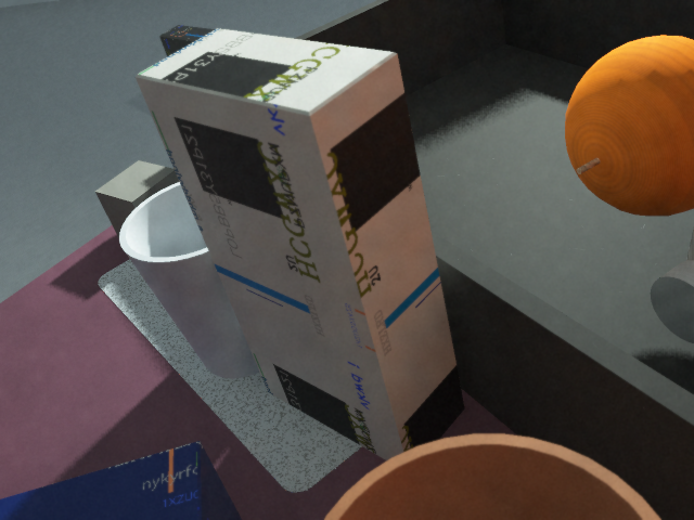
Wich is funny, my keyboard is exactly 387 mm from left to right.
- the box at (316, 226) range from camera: 235 mm
